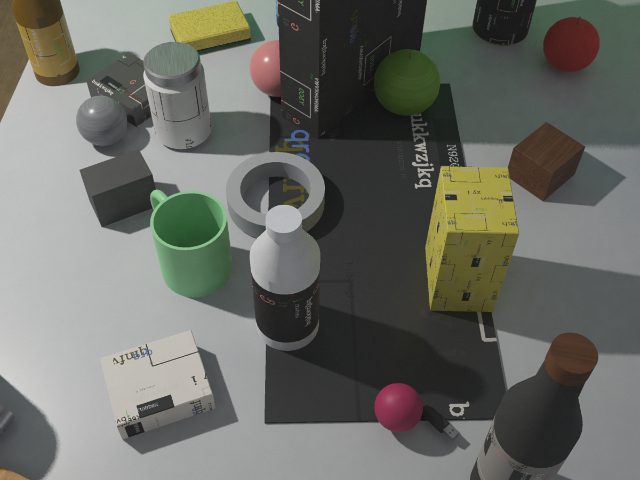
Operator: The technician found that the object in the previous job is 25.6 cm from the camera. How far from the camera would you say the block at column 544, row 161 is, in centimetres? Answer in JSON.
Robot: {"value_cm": 87.1}
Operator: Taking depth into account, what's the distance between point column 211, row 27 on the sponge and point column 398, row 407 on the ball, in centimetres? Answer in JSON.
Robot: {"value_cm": 57.6}
